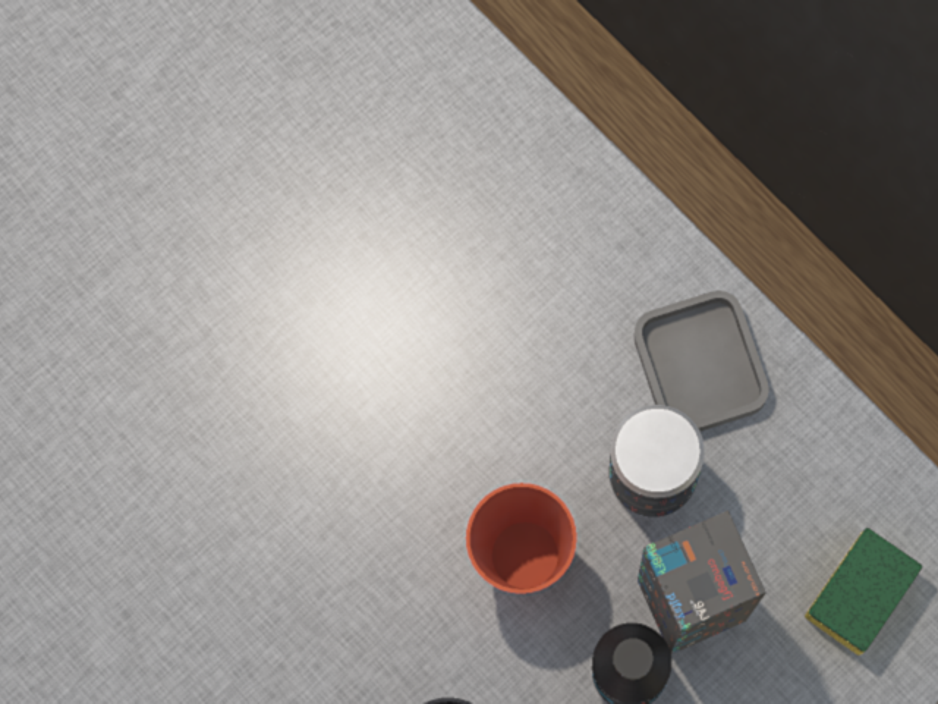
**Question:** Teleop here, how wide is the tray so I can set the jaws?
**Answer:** 0.1 m

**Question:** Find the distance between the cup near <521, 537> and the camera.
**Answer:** 1.75 m

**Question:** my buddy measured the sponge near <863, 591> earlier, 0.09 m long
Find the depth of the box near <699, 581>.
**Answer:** 1.55 m

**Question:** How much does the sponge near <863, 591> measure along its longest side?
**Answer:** 0.09 m

